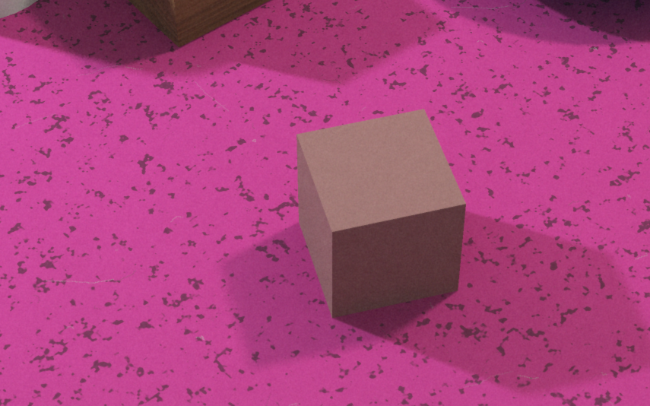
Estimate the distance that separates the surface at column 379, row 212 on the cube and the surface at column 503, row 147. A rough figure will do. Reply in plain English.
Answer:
10 centimetres
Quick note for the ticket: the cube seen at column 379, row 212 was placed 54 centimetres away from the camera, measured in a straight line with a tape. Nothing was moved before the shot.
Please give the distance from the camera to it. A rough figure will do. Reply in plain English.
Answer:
No need to estimate: it's 54 centimetres.
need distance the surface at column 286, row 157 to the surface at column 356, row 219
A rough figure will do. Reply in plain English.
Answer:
It comes to 9 centimetres.
